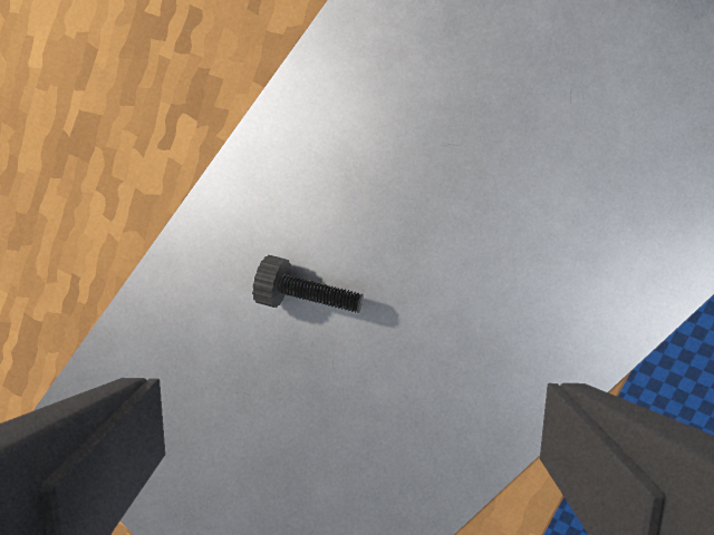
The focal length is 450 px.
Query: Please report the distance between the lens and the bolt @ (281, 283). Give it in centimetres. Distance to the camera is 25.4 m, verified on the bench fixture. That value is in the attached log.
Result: About 25.4 centimeters, going by the photo. Is 25.4 m a typo?
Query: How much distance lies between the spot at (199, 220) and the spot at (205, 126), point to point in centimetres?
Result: 5.7 centimeters
